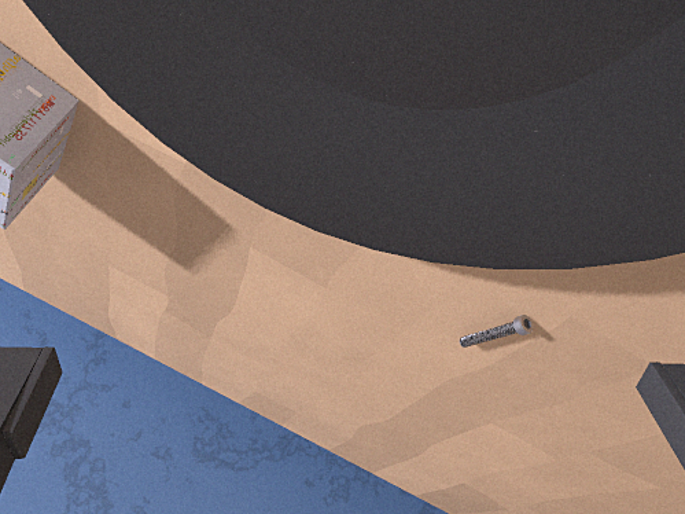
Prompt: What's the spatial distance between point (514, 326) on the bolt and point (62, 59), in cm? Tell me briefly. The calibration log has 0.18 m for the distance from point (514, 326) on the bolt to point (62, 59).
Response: Between point (514, 326) on the bolt and point (62, 59), the distance is 18 centimeters.

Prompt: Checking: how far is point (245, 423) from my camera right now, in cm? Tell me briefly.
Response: The range from the camera to point (245, 423) is 48.6 centimeters.

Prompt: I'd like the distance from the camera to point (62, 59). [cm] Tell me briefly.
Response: The camera is separated from point (62, 59) by 19.1 centimeters.

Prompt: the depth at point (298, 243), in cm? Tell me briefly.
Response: In camera coordinates, point (298, 243) has a depth of 22.6 centimeters.

